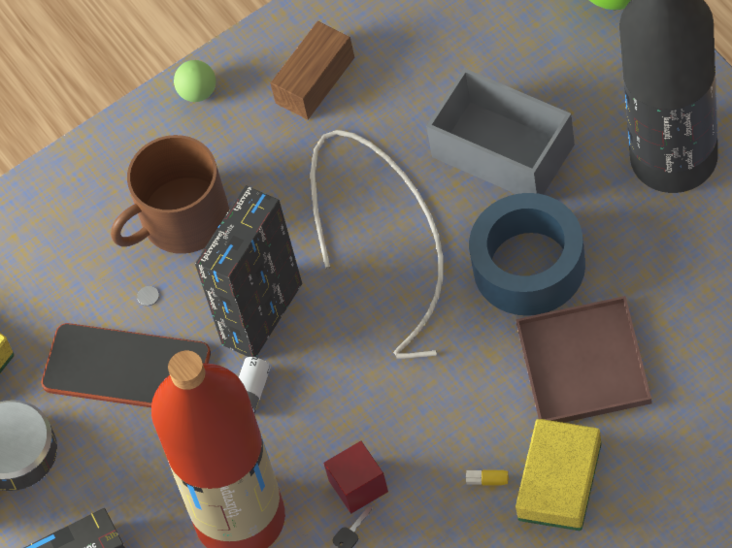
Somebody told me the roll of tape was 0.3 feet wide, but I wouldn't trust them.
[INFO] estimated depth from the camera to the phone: 10.2 feet
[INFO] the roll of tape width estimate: 0.4 feet
